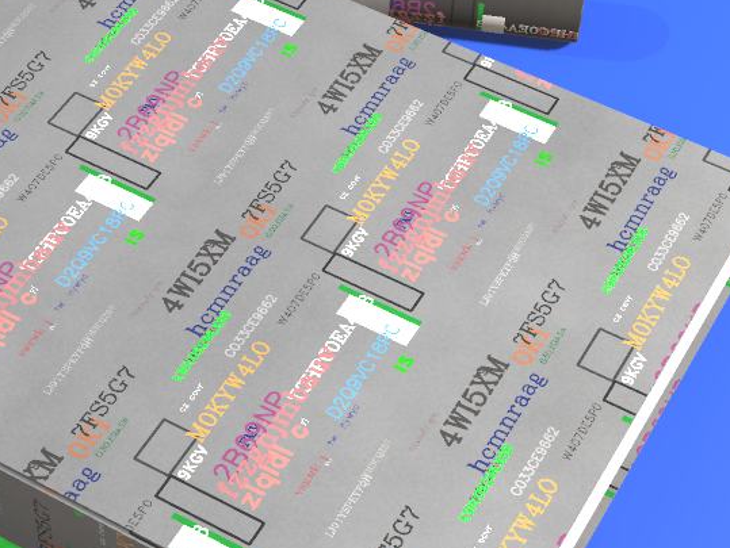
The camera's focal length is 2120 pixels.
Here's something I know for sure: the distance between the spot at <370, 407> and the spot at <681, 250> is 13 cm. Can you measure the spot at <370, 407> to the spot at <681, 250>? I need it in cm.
13 cm.
